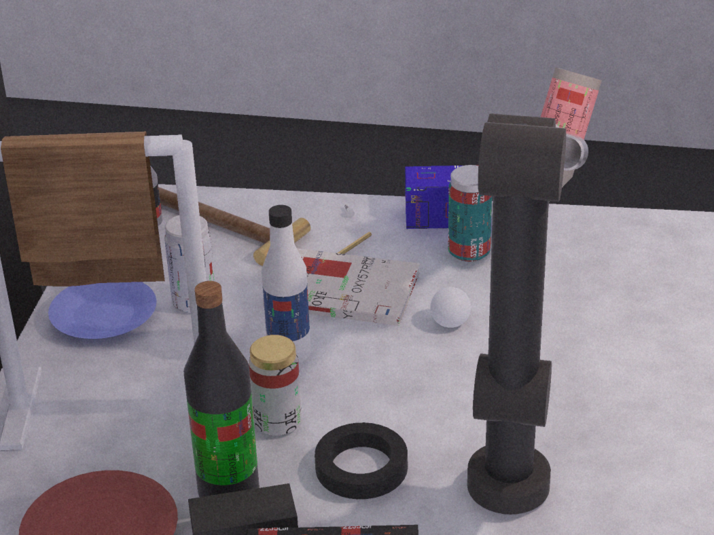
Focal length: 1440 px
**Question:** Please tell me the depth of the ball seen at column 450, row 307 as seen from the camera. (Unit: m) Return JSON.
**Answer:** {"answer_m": 2}

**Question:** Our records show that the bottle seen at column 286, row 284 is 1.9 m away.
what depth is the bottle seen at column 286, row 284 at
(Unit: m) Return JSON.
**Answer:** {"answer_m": 1.9}

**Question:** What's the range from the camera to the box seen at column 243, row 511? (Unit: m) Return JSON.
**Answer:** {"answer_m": 1.69}

